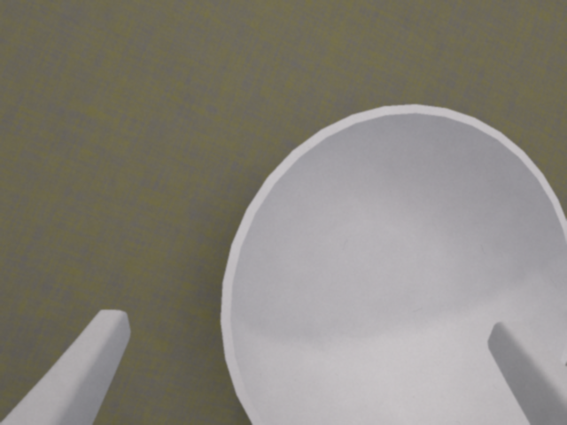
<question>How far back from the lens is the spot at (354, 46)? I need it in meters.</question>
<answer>0.177 m</answer>
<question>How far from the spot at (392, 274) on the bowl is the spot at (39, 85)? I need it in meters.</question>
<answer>0.174 m</answer>
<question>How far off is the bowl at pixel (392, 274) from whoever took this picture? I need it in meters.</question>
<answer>0.178 m</answer>
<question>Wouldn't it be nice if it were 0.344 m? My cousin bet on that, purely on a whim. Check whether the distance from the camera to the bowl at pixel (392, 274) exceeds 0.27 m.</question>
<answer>No</answer>
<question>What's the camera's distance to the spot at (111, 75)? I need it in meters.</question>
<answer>0.154 m</answer>
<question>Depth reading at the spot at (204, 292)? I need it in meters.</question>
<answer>0.163 m</answer>
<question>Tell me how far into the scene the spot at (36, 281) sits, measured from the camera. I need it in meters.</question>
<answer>0.149 m</answer>
